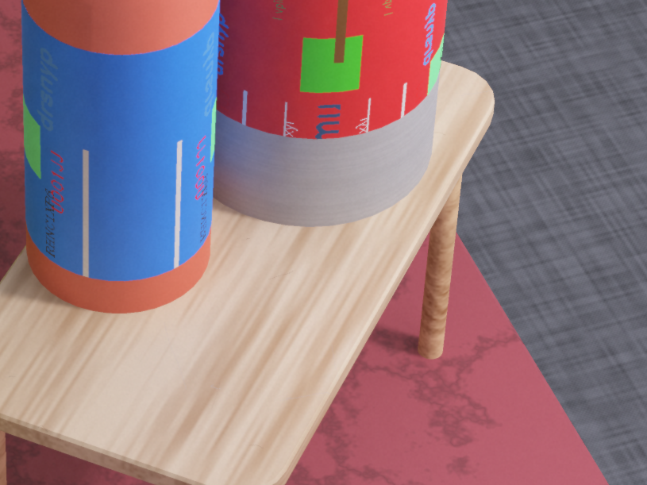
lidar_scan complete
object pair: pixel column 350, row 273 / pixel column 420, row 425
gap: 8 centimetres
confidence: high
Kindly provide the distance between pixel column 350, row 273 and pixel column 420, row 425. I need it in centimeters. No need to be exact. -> 8 centimetres.
